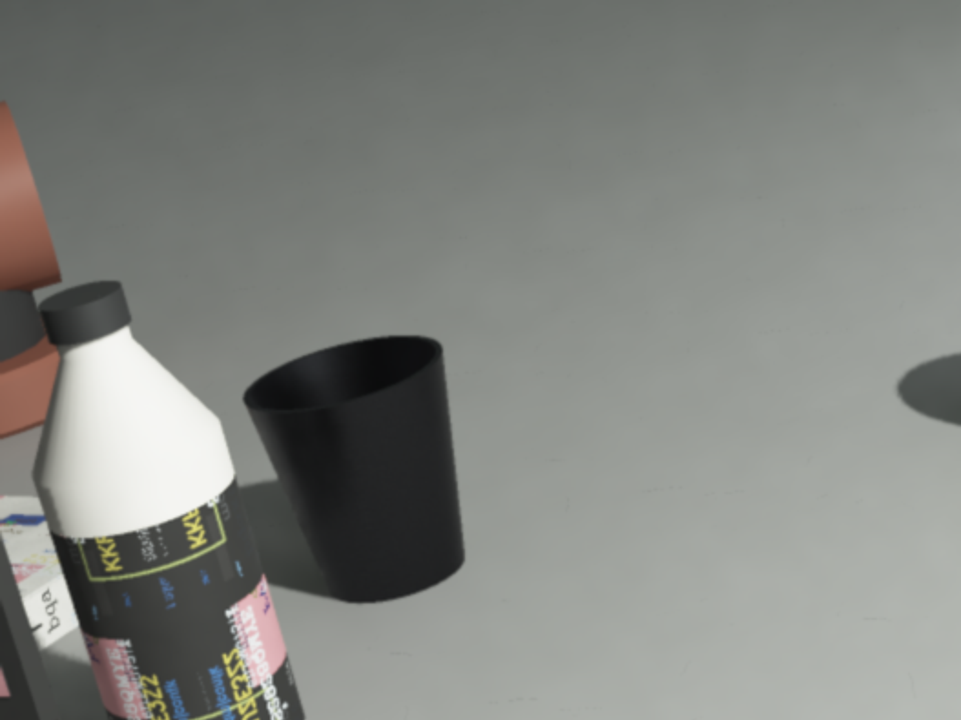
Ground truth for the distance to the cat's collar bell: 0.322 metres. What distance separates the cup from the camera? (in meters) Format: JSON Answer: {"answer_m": 1.111}
